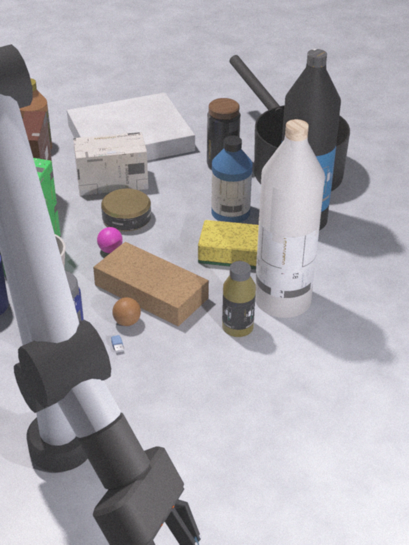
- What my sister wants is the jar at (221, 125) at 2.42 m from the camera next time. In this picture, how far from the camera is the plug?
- 1.35 m
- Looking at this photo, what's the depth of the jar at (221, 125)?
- 1.64 m
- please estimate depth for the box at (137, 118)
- 1.78 m
